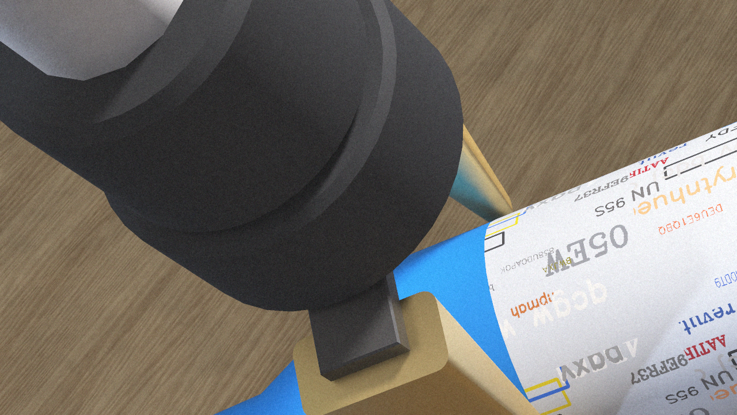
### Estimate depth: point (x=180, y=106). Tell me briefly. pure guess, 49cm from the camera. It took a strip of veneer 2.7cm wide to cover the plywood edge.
Maybe 35.8cm.

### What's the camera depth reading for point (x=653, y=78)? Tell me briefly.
It's about 230.8cm away.

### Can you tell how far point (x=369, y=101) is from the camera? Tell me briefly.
Roughly 39.8cm.

